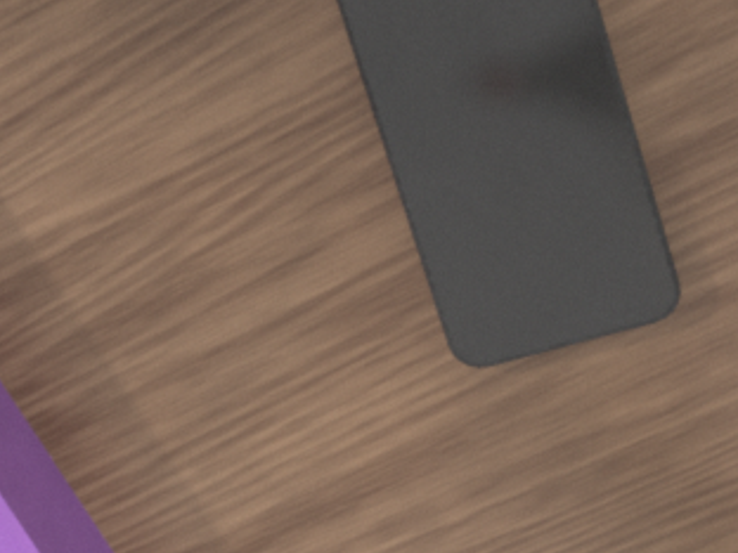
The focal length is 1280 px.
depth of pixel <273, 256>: 41.9 centimeters
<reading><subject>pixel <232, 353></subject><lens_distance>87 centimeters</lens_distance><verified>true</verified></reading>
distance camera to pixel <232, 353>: 87 centimeters
